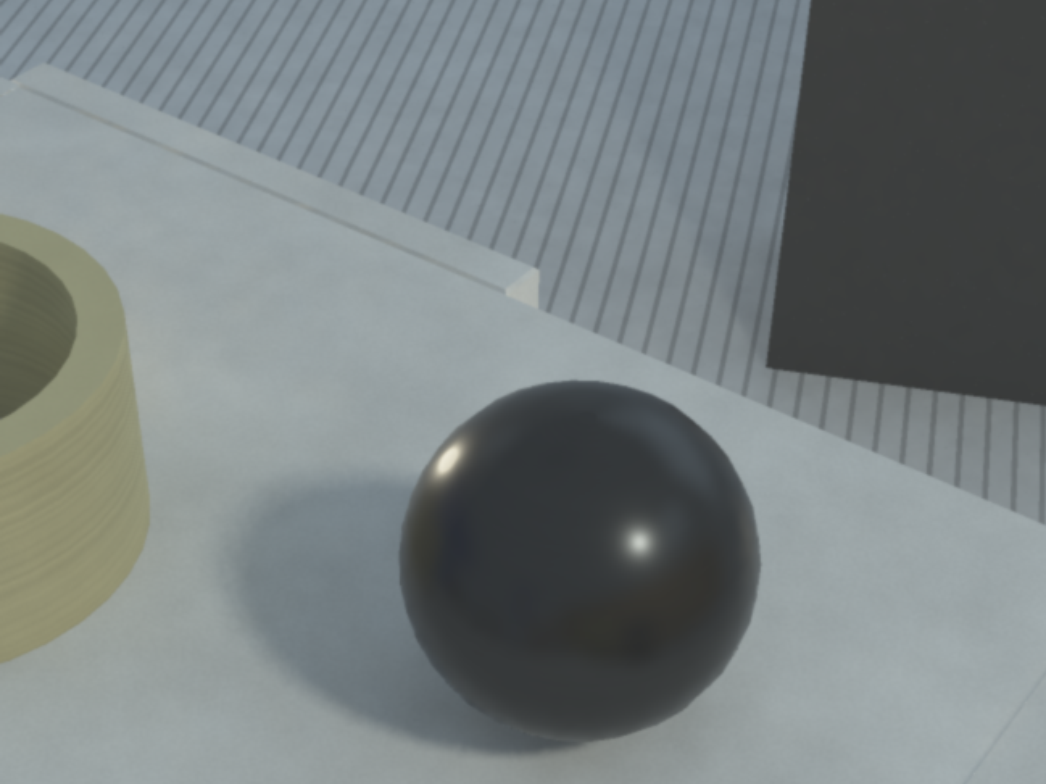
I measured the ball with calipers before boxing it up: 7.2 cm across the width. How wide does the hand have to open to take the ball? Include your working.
Physical span = 7.2 cm (your figure)
Answer: 7.2 cm
